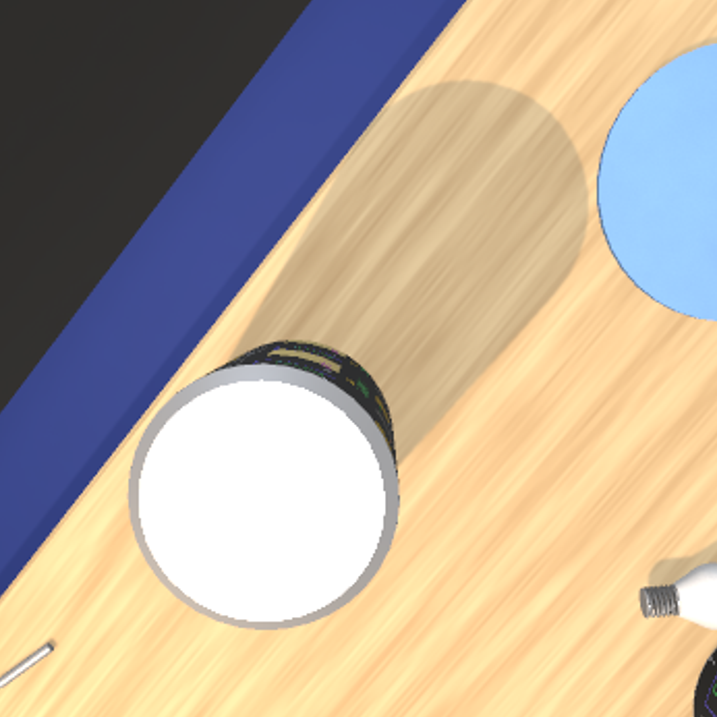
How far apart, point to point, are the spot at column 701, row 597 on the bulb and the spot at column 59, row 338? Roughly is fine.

Roughly 41 in.

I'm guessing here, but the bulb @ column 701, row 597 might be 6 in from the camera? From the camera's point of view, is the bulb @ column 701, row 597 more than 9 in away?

Yep

